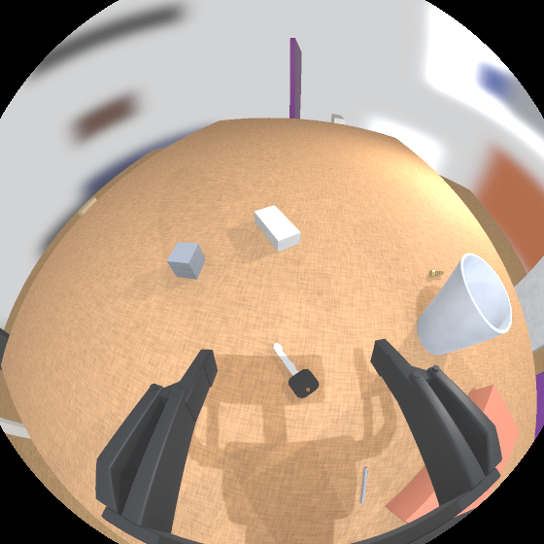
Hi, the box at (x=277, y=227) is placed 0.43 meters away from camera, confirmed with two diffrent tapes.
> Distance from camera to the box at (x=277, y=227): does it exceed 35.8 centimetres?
Yes.
